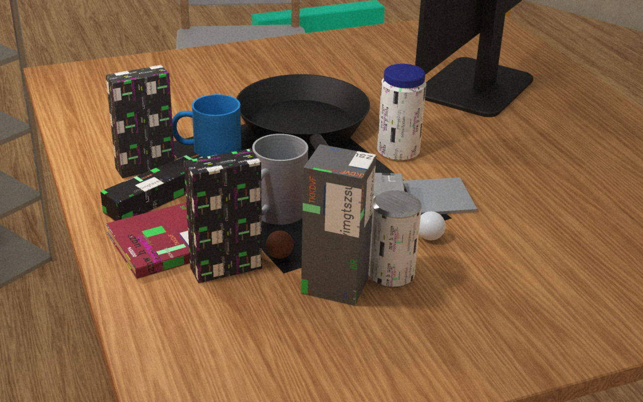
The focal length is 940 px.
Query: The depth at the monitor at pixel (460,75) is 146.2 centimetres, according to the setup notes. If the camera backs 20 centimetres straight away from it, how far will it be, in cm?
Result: It works out to 166.2 centimetres.
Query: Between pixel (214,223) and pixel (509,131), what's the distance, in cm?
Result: I get 52.7 centimetres.
